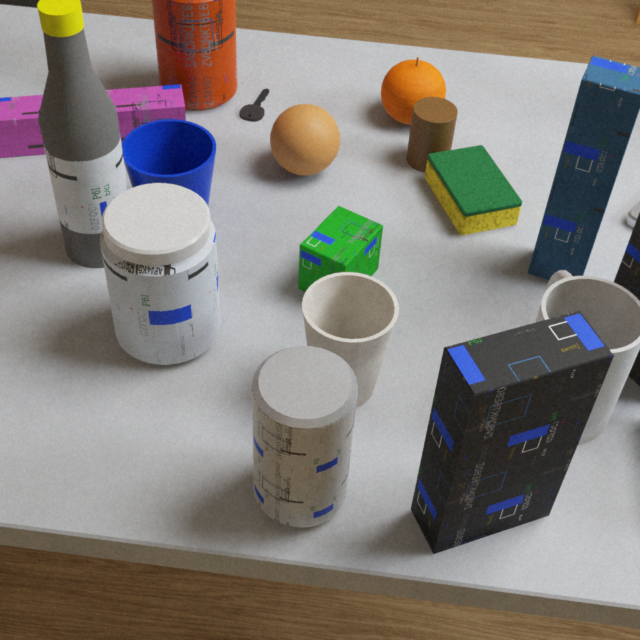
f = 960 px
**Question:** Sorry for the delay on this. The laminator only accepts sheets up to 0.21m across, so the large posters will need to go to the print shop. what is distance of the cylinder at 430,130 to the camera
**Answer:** approx. 0.901m

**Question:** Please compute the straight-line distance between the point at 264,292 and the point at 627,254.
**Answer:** approx. 0.295m

